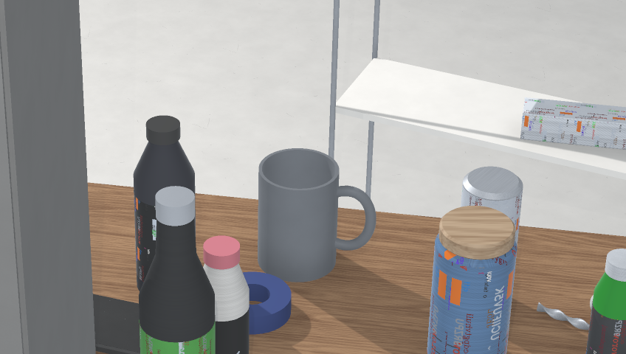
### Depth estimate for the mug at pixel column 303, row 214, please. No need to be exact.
1.7 meters

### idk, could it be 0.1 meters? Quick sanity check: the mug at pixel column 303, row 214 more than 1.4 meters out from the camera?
yes

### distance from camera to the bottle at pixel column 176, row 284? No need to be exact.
1.4 meters

